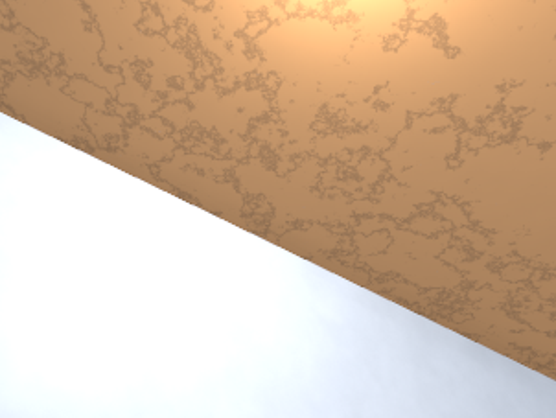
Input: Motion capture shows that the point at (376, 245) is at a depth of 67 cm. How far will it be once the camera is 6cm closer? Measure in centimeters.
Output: 61cm
